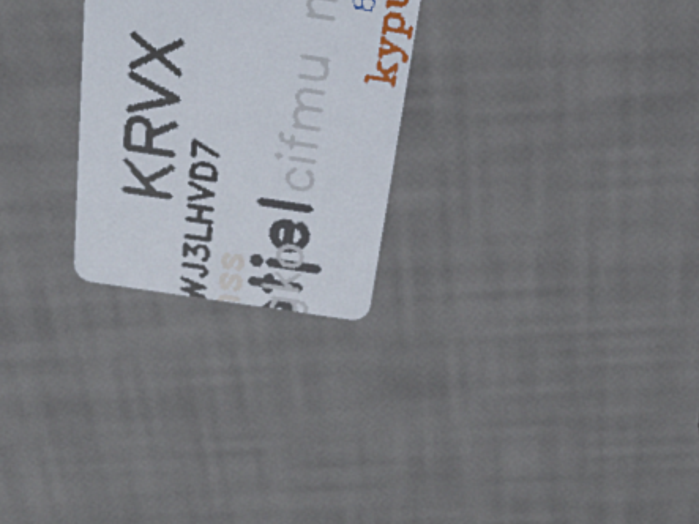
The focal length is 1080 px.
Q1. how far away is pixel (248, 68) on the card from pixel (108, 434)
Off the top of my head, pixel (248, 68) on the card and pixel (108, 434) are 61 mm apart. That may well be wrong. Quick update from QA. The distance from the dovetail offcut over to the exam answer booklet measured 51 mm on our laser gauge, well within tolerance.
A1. 80 mm

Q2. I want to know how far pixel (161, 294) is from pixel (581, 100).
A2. 83 mm

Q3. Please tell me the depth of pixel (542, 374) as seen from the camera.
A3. 203 mm

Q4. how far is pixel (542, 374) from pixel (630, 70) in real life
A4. 60 mm

